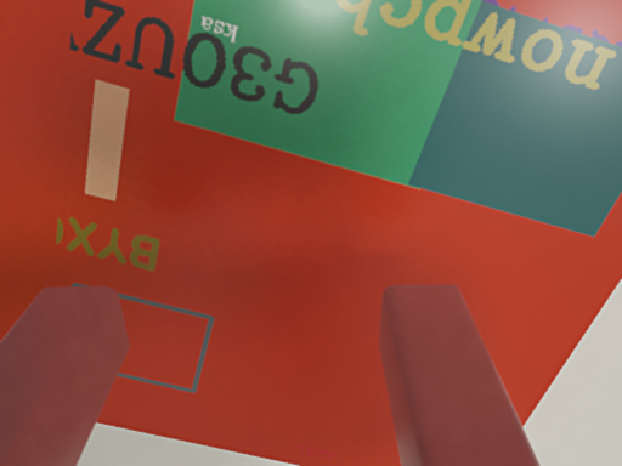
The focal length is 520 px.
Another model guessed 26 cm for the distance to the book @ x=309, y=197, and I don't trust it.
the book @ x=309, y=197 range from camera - 11 cm
